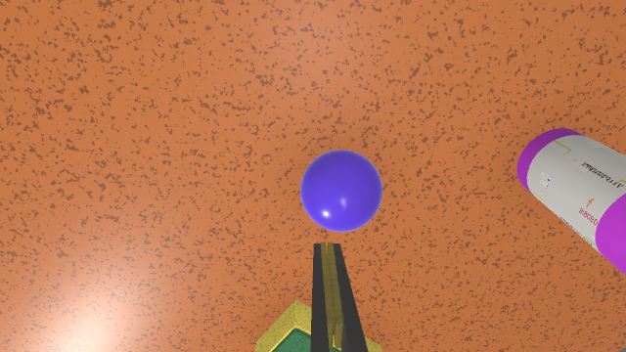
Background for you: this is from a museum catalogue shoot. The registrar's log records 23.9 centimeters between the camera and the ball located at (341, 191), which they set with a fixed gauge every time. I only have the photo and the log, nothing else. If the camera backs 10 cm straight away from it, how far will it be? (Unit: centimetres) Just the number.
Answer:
33.9
